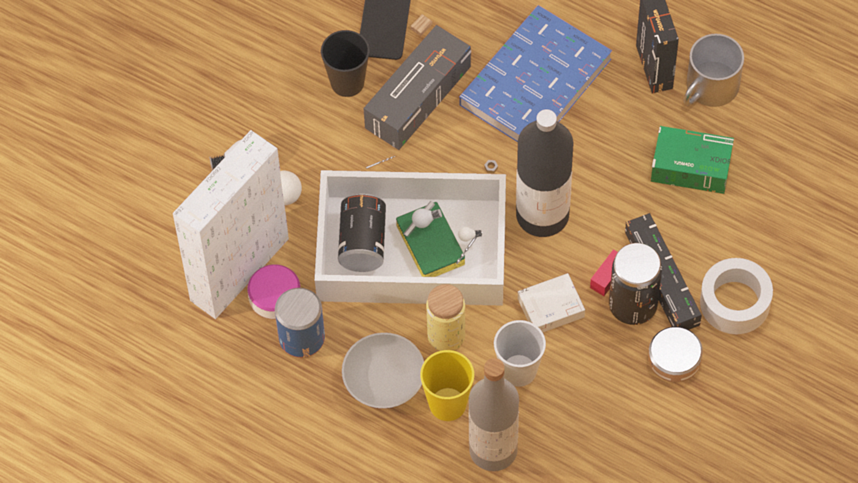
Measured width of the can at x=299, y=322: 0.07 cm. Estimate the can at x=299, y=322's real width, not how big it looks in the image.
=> Roughly 0.07 m. The 0.07 cm figure must have the wrong number or unit.
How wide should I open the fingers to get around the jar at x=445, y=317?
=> 0.06 m
